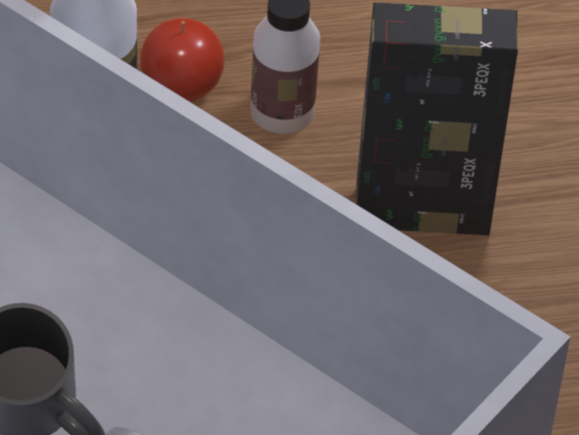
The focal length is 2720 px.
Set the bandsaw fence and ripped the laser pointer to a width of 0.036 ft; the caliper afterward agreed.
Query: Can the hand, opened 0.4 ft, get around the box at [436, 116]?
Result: yes
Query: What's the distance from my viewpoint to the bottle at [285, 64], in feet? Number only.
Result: 6.3
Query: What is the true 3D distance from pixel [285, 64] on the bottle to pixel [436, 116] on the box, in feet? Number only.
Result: 0.5
